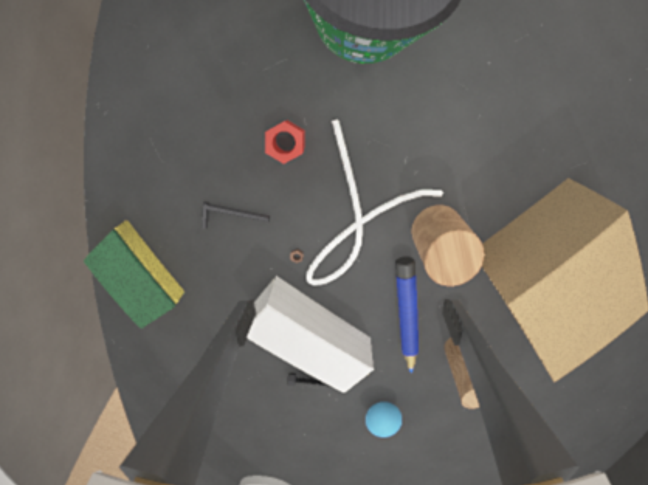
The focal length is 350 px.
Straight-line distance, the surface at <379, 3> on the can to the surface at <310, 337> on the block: 229 mm.
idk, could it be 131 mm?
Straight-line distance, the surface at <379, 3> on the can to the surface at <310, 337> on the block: 229 mm.
